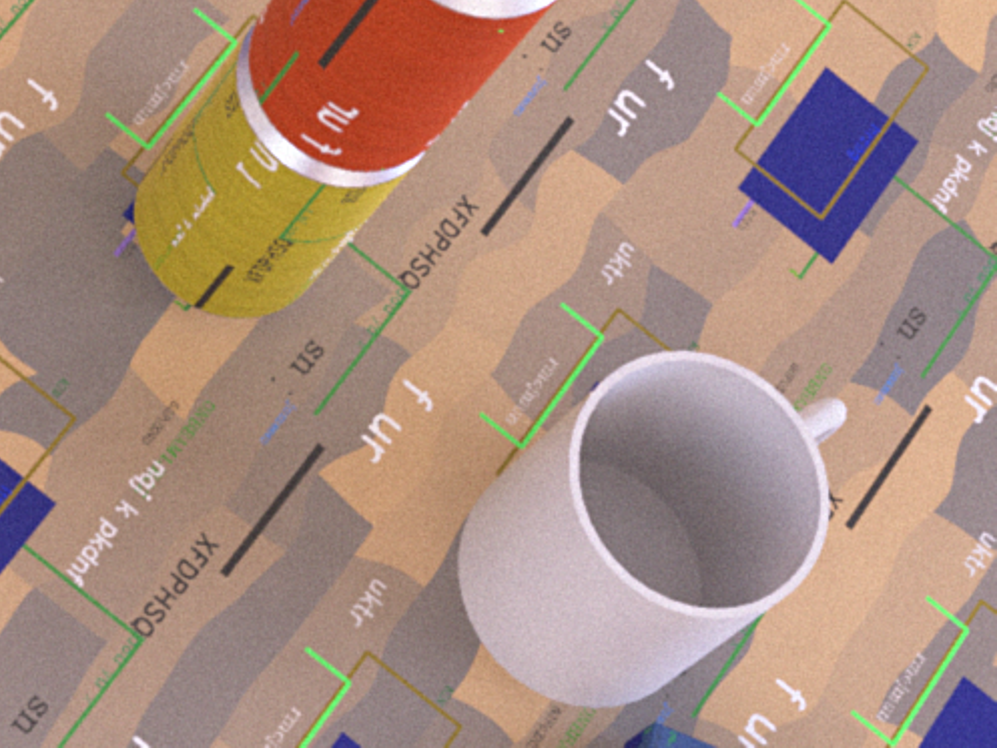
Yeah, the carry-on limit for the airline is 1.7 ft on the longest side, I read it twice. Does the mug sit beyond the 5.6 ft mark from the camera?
No
